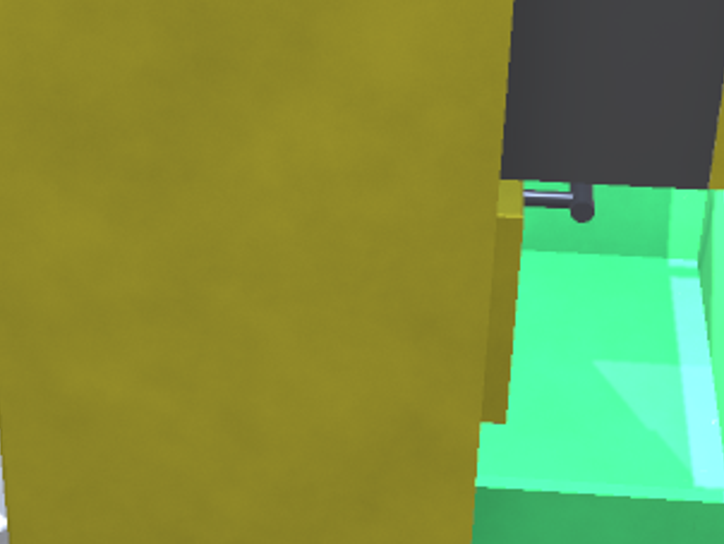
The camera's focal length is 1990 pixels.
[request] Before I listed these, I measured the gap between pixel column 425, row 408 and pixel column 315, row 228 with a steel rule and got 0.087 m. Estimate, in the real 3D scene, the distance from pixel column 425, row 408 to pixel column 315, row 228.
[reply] 0.087 m
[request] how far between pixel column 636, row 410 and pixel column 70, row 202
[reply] About 0.356 m
